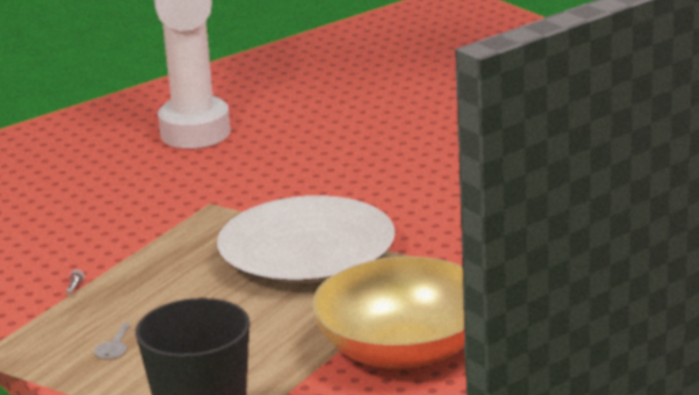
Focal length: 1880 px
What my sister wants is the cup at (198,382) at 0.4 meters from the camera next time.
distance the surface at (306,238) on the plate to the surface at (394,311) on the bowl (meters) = 0.2
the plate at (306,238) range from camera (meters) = 1.8
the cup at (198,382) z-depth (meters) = 1.4
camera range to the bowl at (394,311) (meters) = 1.7
